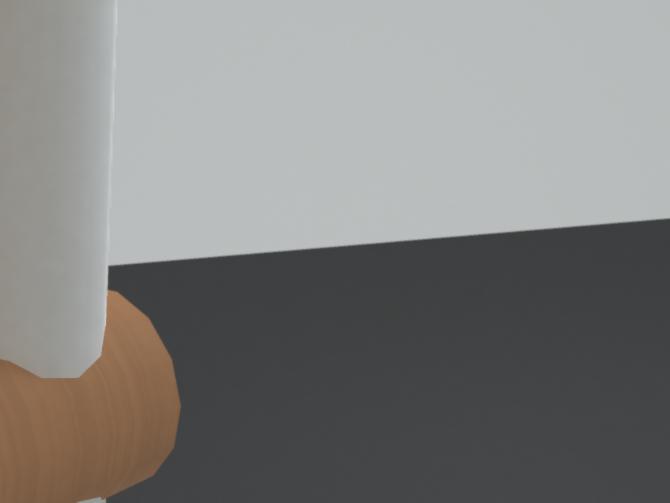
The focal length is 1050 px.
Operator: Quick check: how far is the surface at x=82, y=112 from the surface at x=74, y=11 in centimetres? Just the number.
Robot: 3.3
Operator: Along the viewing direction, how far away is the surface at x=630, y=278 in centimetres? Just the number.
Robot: 478.8
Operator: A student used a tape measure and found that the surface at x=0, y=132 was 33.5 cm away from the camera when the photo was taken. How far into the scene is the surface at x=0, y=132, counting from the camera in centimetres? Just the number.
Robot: 33.5
